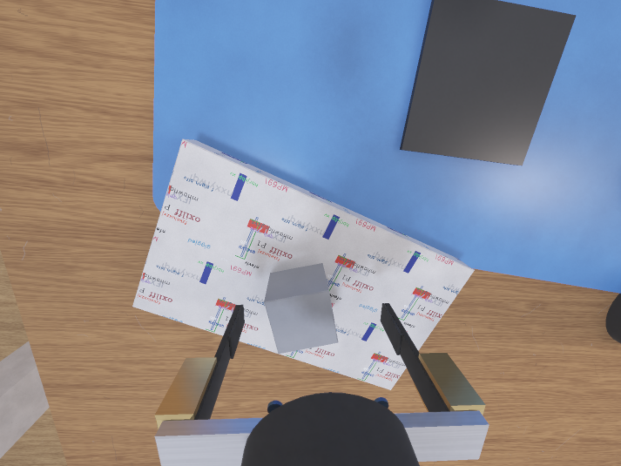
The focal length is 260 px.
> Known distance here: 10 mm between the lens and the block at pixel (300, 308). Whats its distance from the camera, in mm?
Roughly 165 mm. The 10 mm figure must have the wrong number or unit.
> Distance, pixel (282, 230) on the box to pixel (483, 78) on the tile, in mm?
184 mm.
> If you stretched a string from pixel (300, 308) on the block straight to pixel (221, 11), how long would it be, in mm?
202 mm.
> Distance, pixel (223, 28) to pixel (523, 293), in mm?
344 mm.
